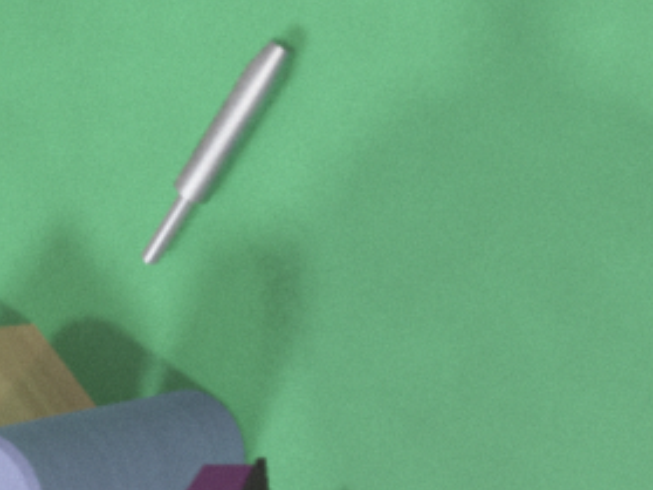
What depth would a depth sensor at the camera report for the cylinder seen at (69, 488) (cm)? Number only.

21.9

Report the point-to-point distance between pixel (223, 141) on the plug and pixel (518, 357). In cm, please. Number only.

7.4

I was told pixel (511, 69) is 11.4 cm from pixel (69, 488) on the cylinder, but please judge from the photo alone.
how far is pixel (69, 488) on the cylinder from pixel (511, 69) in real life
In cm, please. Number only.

10.6

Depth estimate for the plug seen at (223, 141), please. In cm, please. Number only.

25.1

